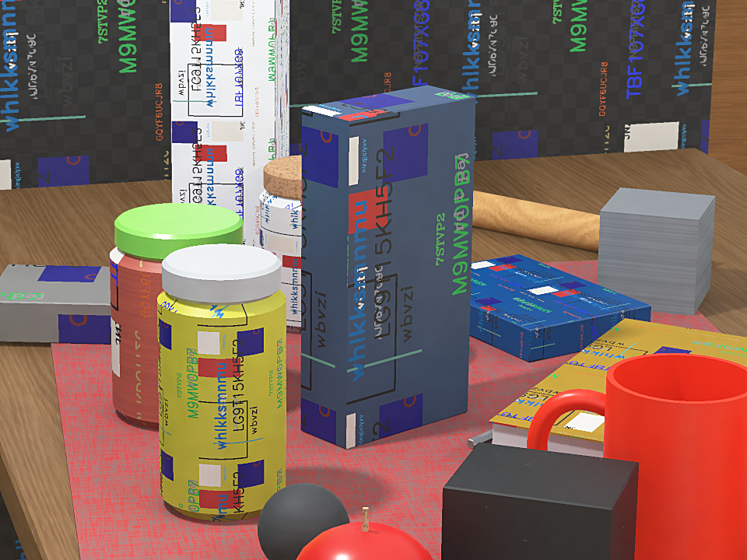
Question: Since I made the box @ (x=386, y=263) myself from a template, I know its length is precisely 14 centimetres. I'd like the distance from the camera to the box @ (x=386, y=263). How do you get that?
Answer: True size ≈ 14.0 cm (as stated)
Edges: (385, 437), (388, 92)
Size in pixels = √((388 - 385)² + (437 - 92)²) = 345 px
Focal length ≈ 2310 px
Depth = focal length × true size / size in pixels = 2310 × 14.0 / 345 = 93.7 cm
